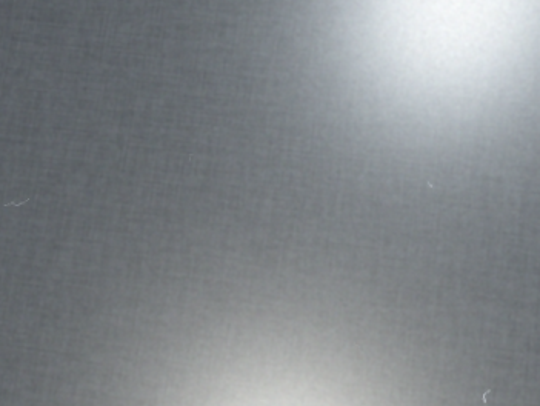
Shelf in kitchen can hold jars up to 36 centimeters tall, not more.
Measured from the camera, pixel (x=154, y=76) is 37.7 centimeters away.
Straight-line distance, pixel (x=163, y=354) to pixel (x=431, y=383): 10.1 centimeters.
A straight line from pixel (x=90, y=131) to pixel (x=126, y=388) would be 10.6 centimeters long.
